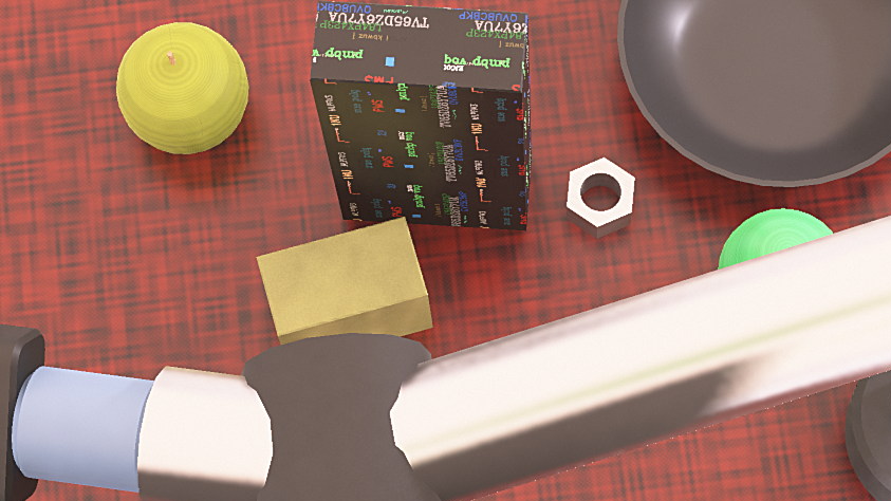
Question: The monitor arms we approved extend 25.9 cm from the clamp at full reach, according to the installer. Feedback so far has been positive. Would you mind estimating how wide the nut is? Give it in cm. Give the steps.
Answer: Depth ≈ 114.5 cm
Edges: (567, 195), (631, 200)
Apparent size = √((631 - 567)² + (200 - 195)²) = 64 px
Focal length ≈ 2310 px
Physical size = depth · apparent size / focal length = 114.5 · 64 / 2310 = 3.2 cm
